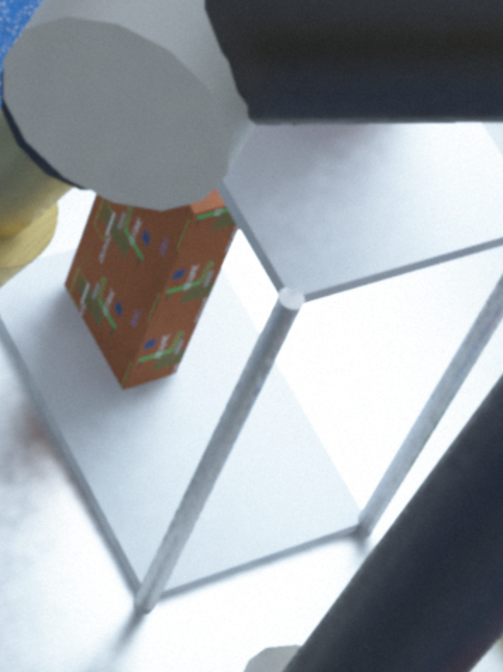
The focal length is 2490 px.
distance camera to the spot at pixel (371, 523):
154 cm
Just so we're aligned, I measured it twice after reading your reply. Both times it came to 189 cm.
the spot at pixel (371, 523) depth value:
189 cm
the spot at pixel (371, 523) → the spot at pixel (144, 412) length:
19 cm
